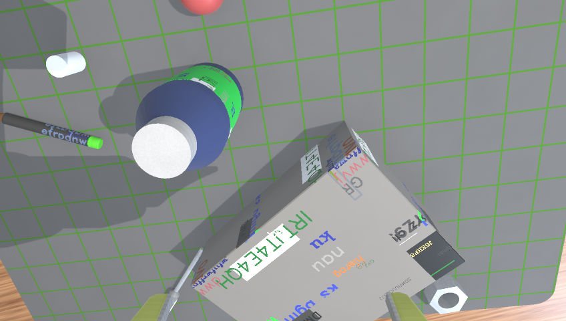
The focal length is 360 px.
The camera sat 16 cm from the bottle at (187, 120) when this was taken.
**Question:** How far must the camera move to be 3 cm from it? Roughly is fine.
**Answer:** 13 cm.

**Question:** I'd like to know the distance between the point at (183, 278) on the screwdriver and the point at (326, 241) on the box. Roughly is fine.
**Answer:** 14 cm.

